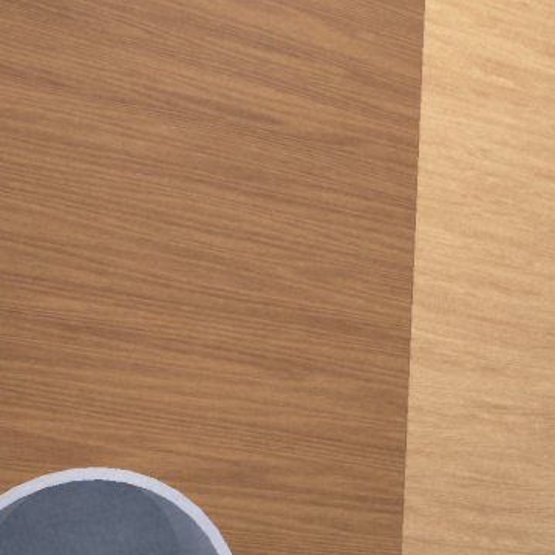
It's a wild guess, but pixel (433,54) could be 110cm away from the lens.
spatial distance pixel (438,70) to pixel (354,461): 111.4cm
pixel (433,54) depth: 125.2cm
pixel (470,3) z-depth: 132.3cm
